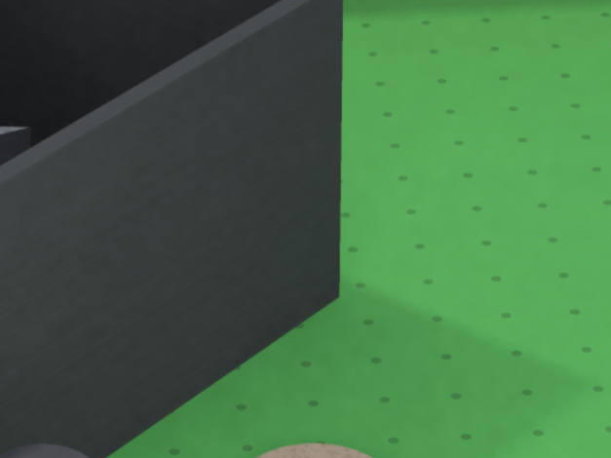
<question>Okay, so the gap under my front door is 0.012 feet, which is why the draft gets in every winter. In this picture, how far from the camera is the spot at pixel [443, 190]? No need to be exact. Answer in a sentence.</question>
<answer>That's 8 feet.</answer>
